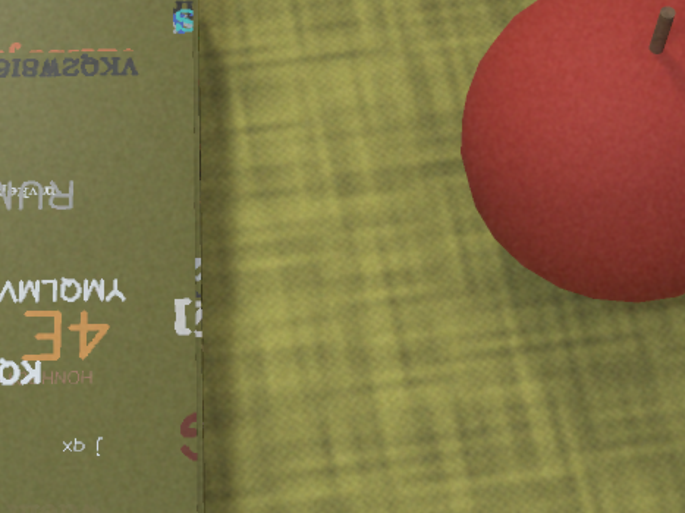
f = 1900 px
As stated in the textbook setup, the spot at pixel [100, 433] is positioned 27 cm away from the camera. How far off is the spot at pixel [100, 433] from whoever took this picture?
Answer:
You said it's 27 cm.
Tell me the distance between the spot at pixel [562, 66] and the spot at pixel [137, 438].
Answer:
I get 8 cm.
